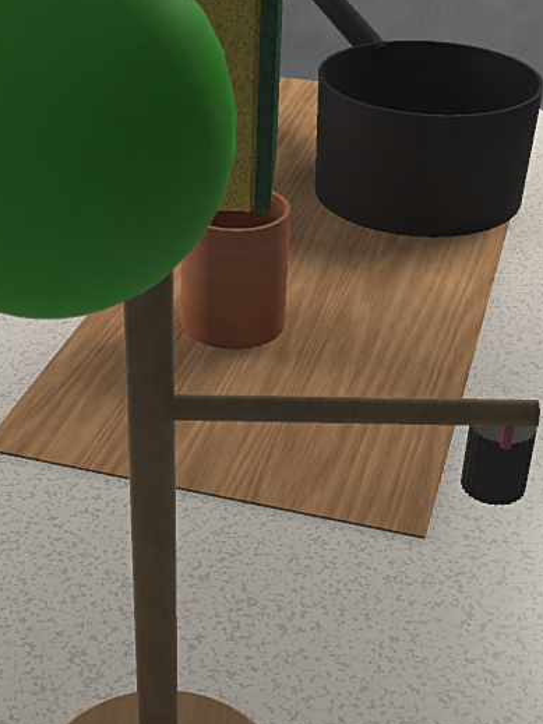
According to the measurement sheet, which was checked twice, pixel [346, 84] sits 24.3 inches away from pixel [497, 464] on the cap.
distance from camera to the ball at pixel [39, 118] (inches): 6.6
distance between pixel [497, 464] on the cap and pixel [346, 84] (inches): 24.3
